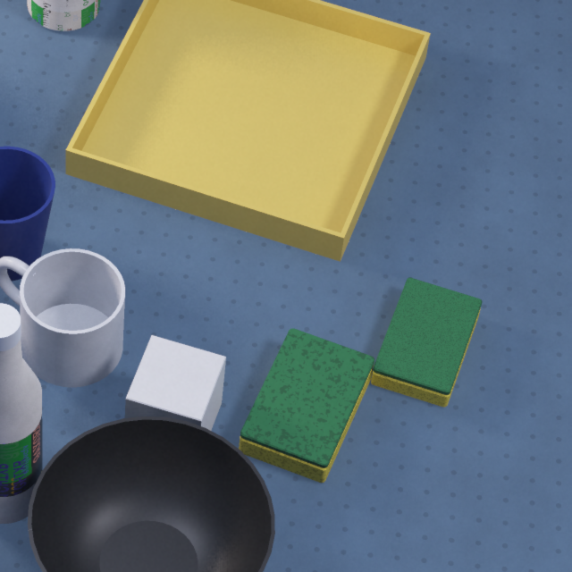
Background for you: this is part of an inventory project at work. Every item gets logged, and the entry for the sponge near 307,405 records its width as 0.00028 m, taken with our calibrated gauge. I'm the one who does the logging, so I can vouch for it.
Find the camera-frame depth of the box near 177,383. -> It's 1.95 m away.
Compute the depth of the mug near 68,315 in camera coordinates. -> Close to 2.07 m.
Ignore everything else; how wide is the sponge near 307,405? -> Roughly 0.08 m. The 0.00028 m figure must have the wrong number or unit.
